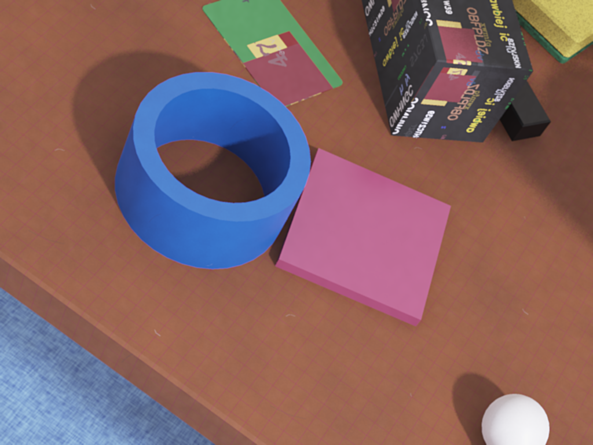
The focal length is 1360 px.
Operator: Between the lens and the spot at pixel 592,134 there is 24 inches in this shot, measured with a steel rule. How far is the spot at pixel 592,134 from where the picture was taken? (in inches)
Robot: 24
